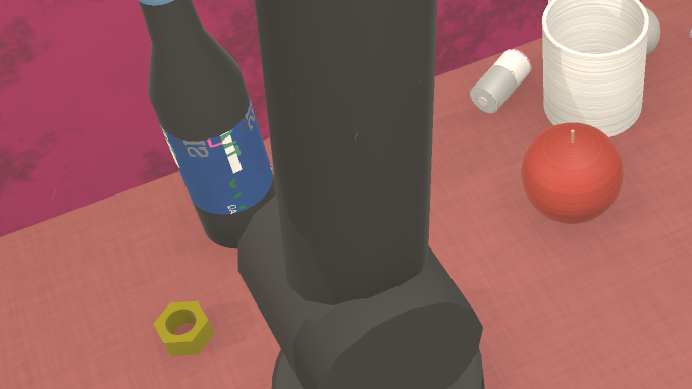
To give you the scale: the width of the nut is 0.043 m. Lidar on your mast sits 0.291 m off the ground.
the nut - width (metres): 0.043
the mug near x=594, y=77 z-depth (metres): 1.064
